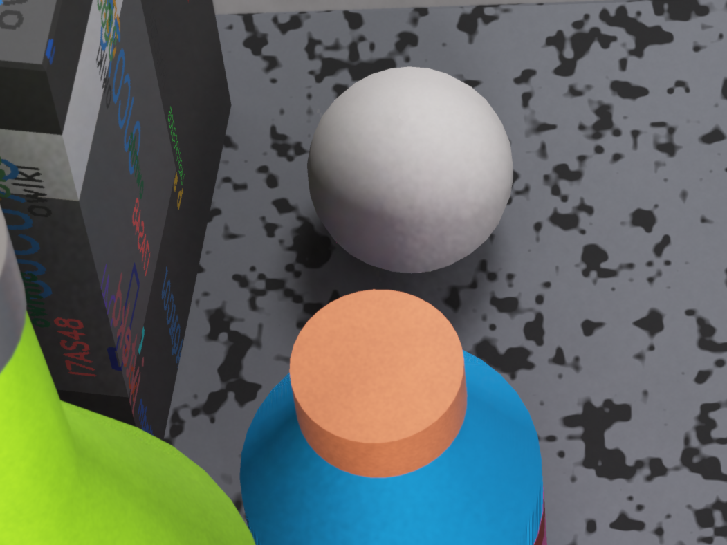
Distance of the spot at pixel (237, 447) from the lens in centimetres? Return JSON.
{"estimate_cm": 80.9}

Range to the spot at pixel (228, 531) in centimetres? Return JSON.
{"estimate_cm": 58.3}

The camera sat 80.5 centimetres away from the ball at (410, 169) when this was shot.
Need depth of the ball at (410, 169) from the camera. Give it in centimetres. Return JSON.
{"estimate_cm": 80.5}

